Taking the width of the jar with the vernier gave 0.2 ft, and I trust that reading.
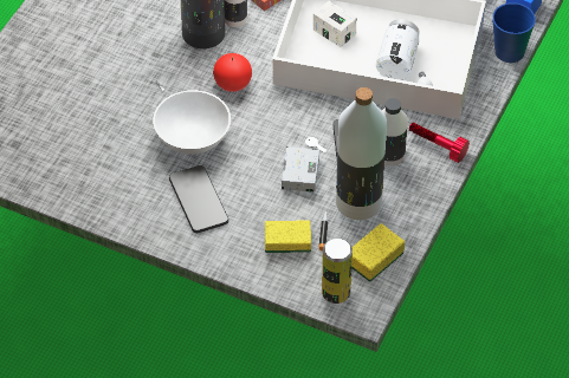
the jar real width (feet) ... 0.2
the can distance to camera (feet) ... 10.2
